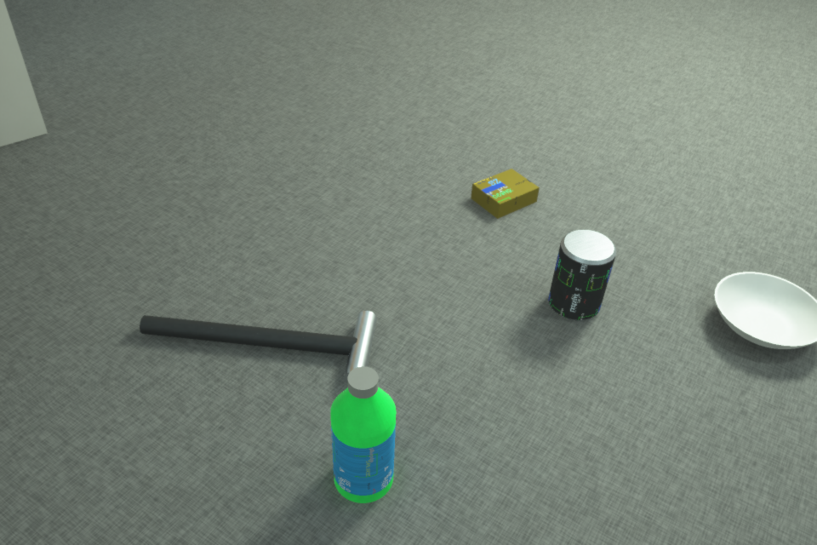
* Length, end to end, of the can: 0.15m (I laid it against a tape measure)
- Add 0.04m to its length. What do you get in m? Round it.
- It works out to 0.19m.
